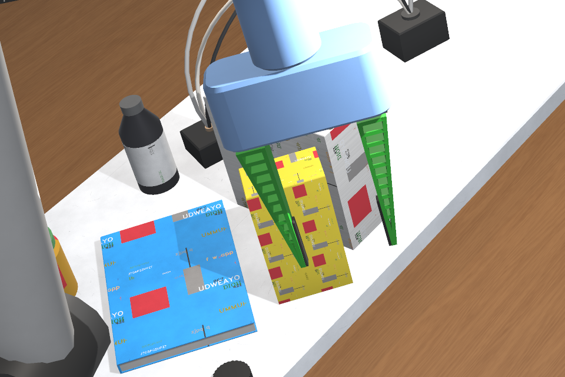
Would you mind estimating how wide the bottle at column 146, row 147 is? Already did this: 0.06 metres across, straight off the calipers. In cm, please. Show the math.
Actual size = 6.0 cm, as given
So the width is 6.0 cm.
